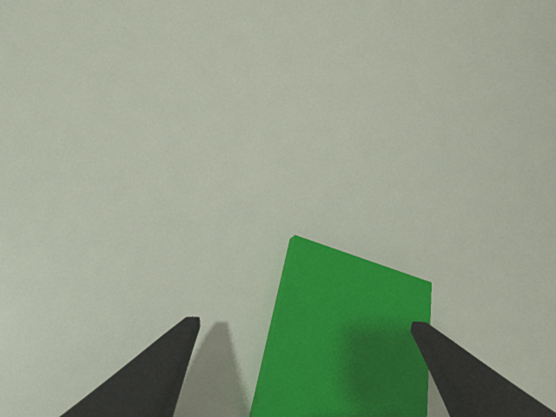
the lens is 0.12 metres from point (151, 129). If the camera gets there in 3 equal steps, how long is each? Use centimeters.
4 cm
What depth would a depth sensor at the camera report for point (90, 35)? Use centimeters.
around 12.5 cm
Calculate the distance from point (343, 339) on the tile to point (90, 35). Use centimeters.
around 13.9 cm
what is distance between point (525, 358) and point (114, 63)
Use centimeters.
around 19.5 cm
